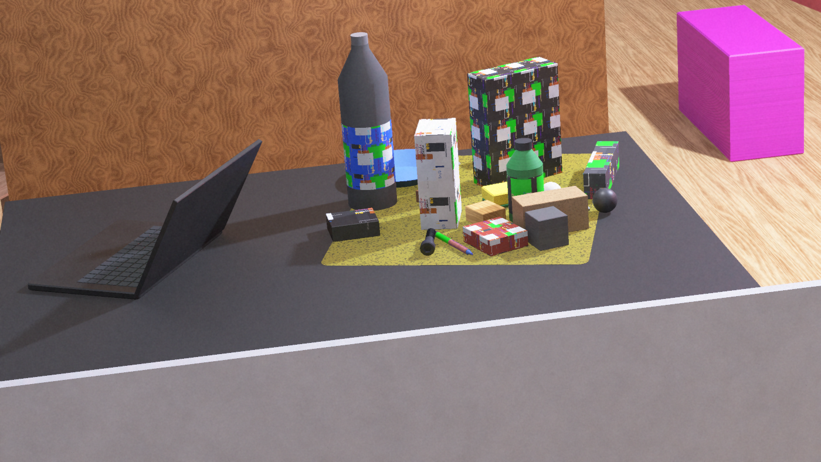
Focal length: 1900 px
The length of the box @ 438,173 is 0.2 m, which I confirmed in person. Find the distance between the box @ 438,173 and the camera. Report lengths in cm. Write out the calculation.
Real span = 20.0 cm (from the question)
Opposite edges: (434, 119), (441, 228)
Span in pixels = sqrt((441 - 434)**2 + (228 - 119)**2) = 109 px
Depth = focal length * real span / span in pixels = 1900 * 20.0 / 109 = 348.6 cm
